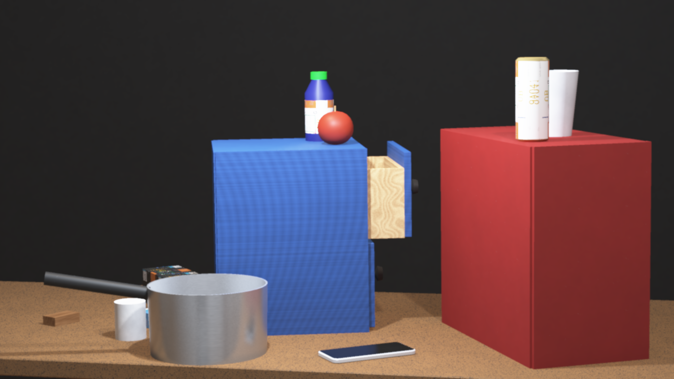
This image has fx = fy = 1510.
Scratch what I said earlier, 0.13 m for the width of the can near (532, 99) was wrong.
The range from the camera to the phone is 2.46 m.
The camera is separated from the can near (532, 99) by 2.4 m.
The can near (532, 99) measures 0.05 m across.
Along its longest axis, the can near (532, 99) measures 0.13 m.
